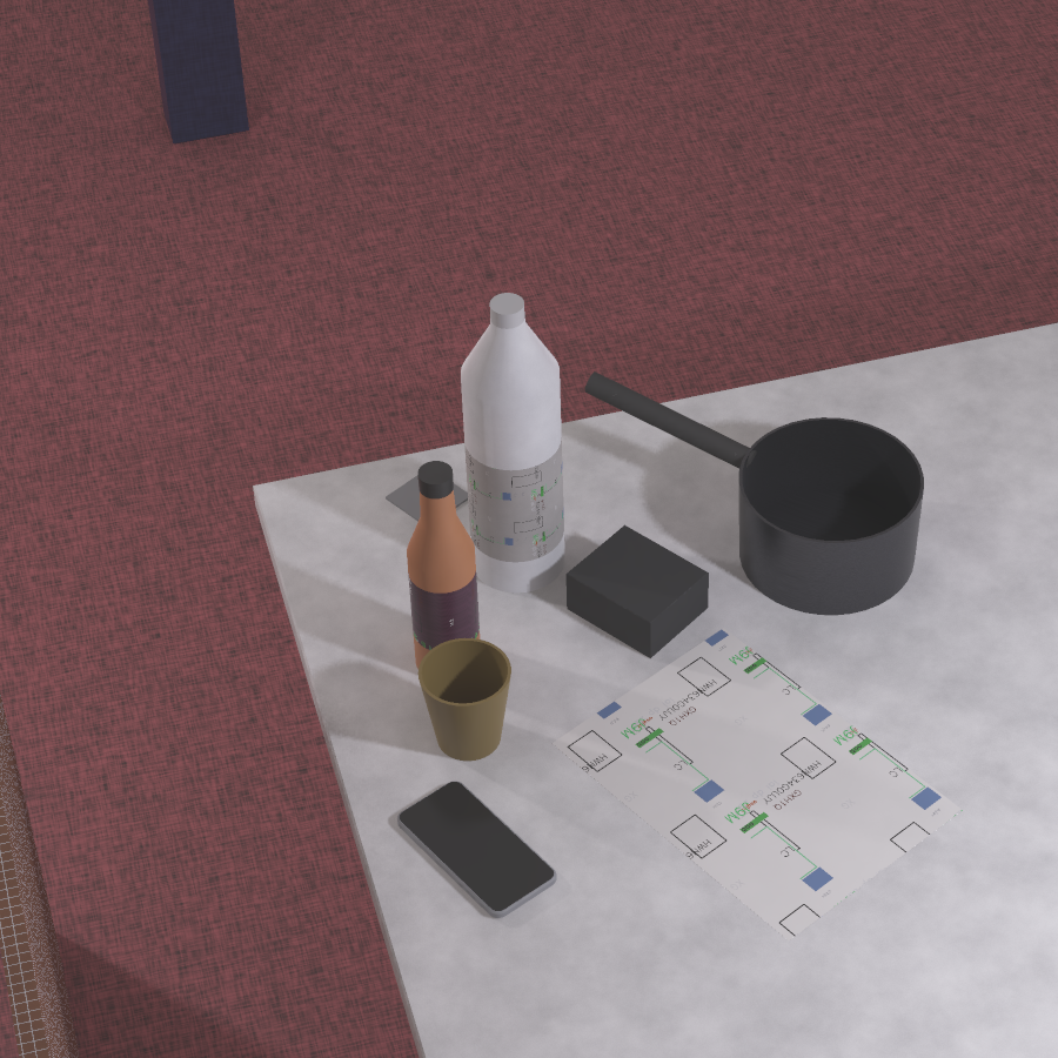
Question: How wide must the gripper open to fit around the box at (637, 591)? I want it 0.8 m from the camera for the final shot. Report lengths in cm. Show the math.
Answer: Distance from the camera ≈ 262.0 cm
Edges: (584, 559), (690, 622)
Apparent size = √((690 - 584)² + (622 - 559)²) = 123 px
Focal length ≈ 2860 px
Real size = distance from the camera · apparent size / focal length = 262.0 · 123 / 2860 = 11.3 cm
